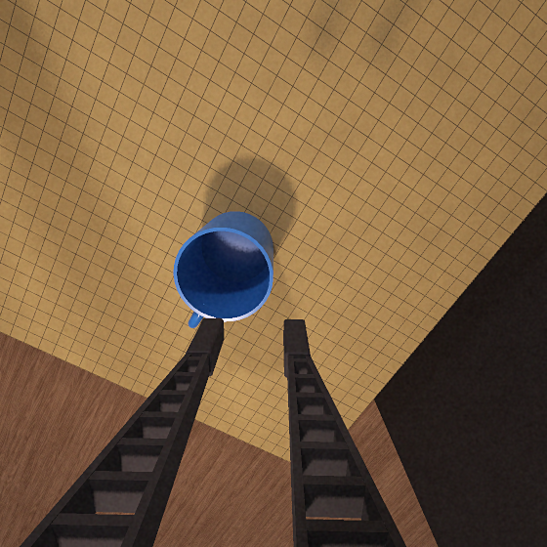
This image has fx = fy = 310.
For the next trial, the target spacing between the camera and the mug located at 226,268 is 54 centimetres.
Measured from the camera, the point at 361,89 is 31.7 centimetres away.
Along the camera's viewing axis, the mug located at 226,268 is 37.2 centimetres out.
